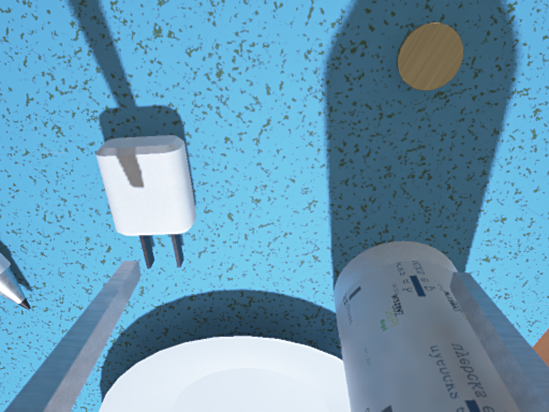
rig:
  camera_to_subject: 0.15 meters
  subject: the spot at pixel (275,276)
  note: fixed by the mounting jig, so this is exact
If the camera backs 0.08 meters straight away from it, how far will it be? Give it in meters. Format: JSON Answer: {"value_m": 0.23}
